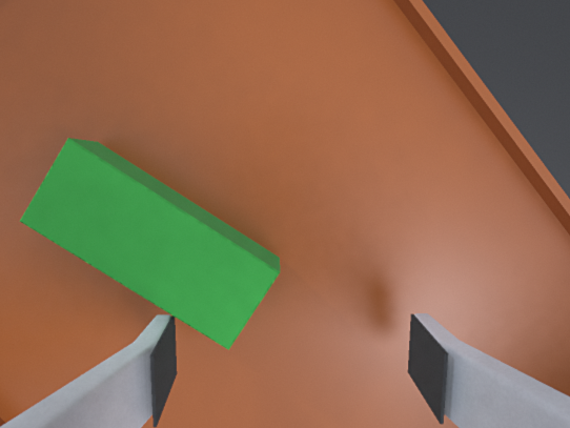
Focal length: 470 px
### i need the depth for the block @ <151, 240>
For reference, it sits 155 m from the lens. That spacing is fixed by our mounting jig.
It looks closer to 155 millimeters, so I'd double-check that 155 m.

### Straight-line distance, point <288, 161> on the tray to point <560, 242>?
111 millimeters

